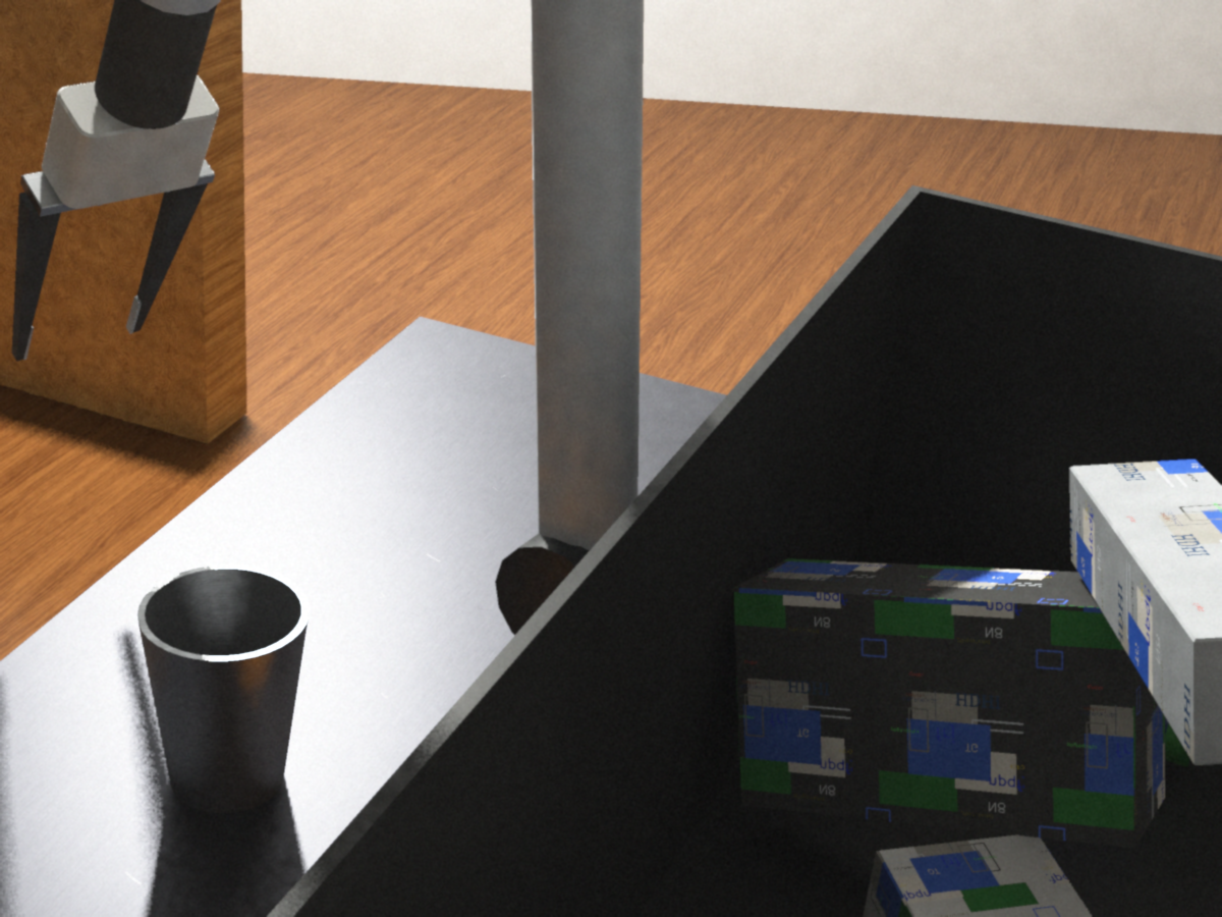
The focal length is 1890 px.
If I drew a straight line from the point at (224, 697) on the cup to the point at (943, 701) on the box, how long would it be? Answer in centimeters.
The distance is about 28.5 cm.
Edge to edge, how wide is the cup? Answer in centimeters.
That'd be about 6 cm.
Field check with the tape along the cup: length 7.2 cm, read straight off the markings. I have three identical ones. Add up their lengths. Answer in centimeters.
That comes to 21.6 cm.
